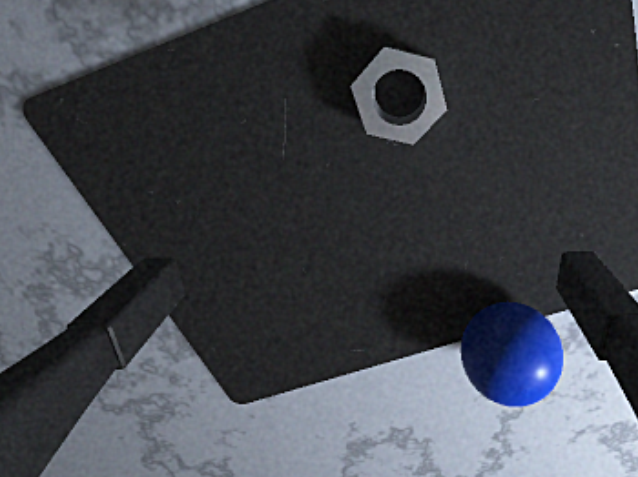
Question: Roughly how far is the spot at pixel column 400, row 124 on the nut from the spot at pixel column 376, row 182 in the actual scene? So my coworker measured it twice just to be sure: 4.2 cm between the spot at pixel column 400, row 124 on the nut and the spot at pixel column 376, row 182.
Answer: 4.2 cm

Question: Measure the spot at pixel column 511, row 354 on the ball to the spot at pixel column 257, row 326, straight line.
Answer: ~15.5 cm

